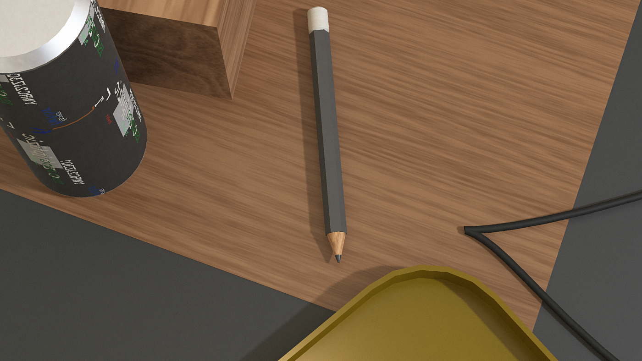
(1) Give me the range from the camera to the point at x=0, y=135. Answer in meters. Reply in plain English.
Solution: Approximately 0.528 metres.
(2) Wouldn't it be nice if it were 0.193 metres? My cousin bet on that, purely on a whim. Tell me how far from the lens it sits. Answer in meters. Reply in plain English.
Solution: Close to 0.528 metres.
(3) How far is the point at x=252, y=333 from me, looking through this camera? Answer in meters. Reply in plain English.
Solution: I'd estimate 0.497 metres.
